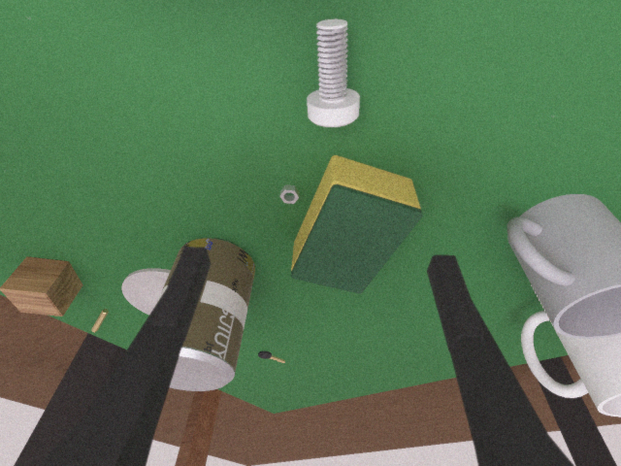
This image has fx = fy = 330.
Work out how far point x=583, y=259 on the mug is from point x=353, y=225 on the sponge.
0.151 m

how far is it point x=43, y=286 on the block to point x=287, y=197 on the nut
0.249 m

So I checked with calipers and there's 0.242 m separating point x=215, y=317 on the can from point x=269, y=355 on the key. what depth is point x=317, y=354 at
0.459 m

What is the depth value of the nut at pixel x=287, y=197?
0.258 m

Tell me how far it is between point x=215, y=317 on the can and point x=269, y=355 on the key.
0.242 m

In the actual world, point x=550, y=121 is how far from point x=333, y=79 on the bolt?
0.146 m

